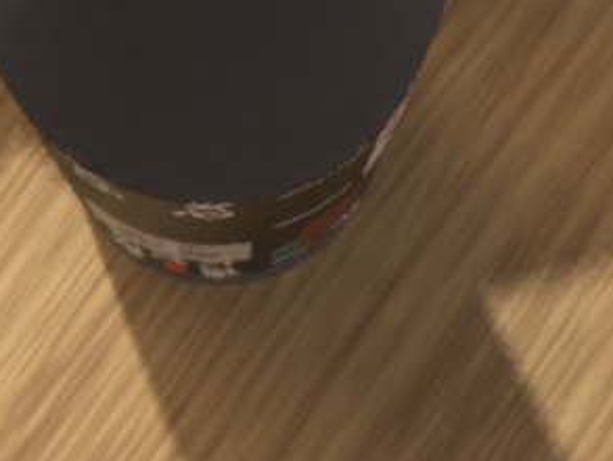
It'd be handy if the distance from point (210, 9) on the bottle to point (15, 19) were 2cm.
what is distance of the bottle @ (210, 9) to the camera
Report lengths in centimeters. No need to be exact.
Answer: approx. 16cm
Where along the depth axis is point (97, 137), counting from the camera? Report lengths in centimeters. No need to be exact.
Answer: approx. 18cm
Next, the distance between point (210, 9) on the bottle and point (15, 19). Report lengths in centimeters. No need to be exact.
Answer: approx. 3cm
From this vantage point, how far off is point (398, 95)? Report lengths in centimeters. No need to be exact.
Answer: approx. 18cm
